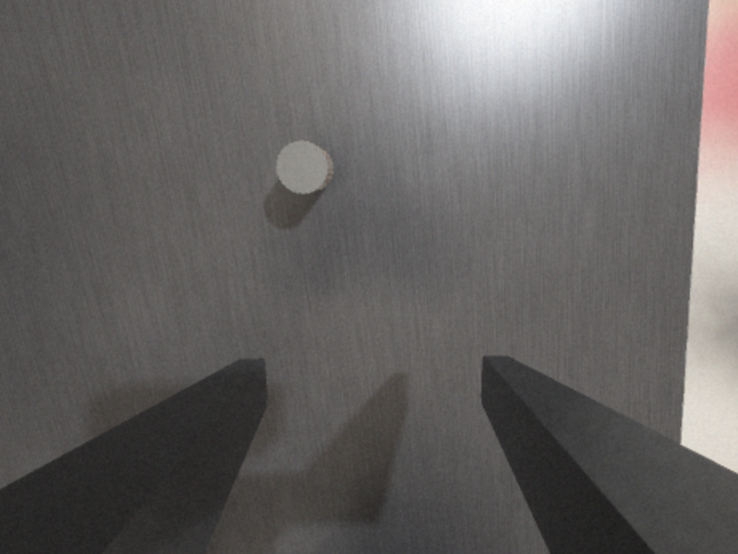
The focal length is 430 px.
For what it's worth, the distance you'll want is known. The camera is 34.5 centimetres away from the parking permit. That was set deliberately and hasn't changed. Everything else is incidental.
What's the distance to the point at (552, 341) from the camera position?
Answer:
18.3 centimetres.
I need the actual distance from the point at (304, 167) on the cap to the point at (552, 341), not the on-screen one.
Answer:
Estimated: 12.6 centimetres.
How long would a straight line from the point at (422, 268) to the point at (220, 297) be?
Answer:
Roughly 8.4 centimetres.
